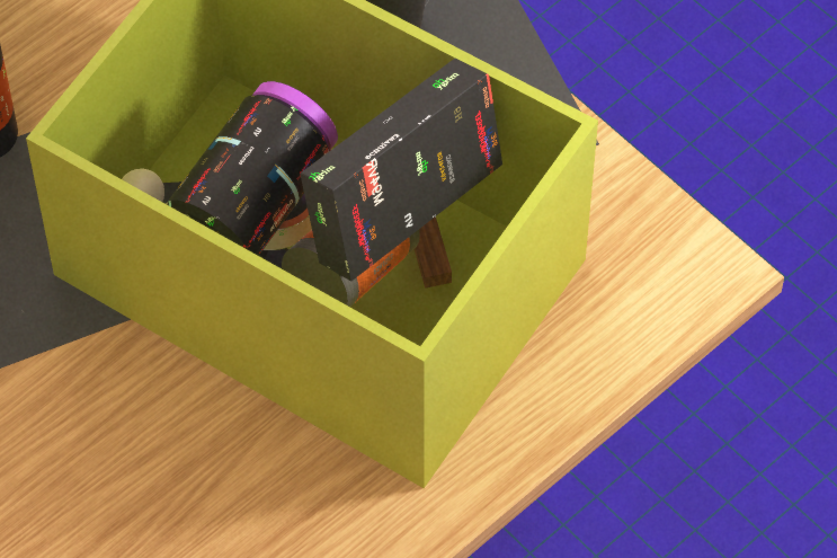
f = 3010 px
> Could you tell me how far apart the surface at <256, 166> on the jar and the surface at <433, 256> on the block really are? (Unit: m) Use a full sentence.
Between the surface at <256, 166> on the jar and the surface at <433, 256> on the block, the distance is 0.23 meters.
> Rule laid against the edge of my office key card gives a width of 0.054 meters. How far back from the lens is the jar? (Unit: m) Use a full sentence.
The camera is separated from the jar by 2.44 meters.
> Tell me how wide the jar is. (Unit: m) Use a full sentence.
The physical width of the jar comes out to 0.08 meters.
